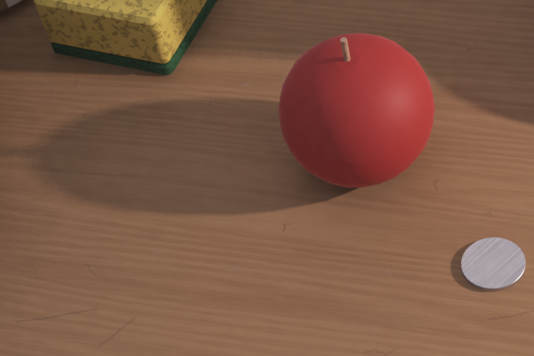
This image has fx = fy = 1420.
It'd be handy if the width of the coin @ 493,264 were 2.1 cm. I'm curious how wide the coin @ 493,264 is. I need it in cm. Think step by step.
Depth ≈ 52.2 cm
Opposite edges: (460, 264), (525, 264)
Size in the image = 525 - 460 = 65 px
True size = depth · size in the image / focal length = 52.2 · 65 / 1420 = 2.4 cm
